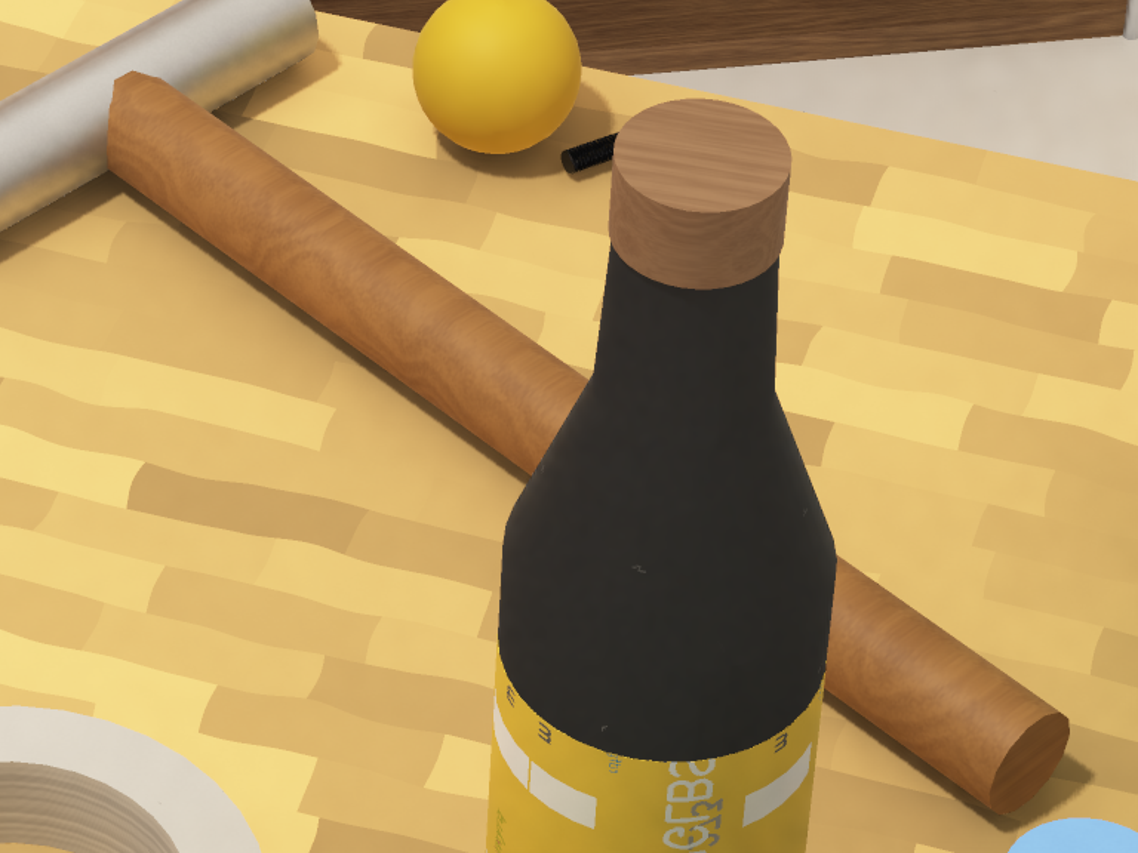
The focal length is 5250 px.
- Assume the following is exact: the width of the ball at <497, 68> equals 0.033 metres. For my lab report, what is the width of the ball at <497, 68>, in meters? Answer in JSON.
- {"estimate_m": 0.033}
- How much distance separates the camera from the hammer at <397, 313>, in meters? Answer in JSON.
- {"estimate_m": 0.976}
